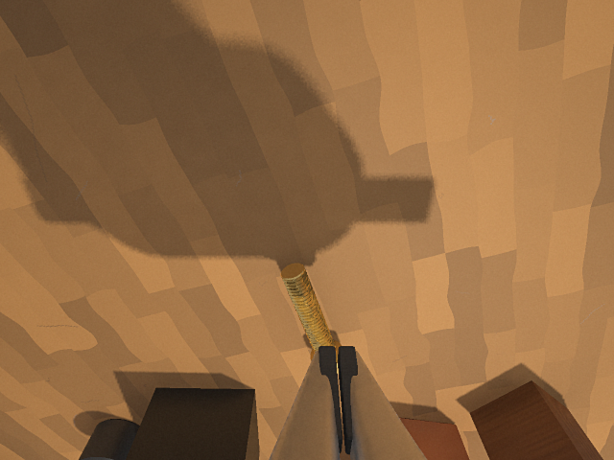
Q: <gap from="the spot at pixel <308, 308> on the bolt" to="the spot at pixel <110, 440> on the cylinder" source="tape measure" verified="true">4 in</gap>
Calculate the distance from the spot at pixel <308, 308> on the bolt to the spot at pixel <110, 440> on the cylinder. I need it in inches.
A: 4 in
